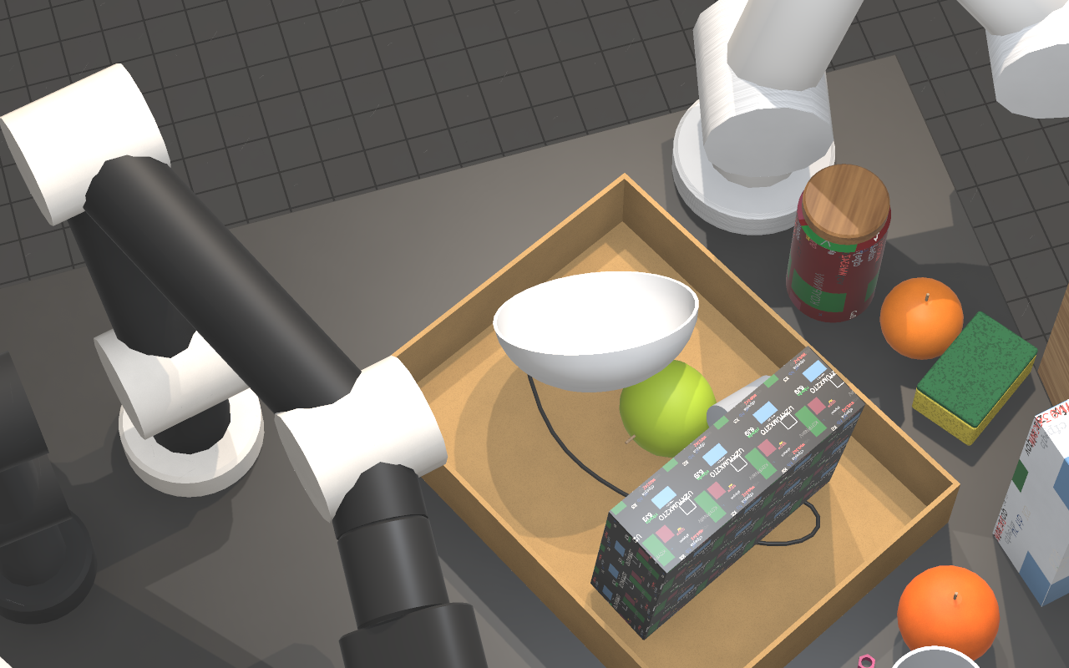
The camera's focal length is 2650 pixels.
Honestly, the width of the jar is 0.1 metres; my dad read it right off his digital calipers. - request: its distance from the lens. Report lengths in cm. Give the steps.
True size = 10.0 cm, as given
Edges: (794, 233), (882, 253)
Size in the image = sqrt((882 - 794)**2 + (253 - 233)**2) = 90 px
Distance = focal length * true size / size in the image = 2650 * 10.0 / 90 = 294.4 cm
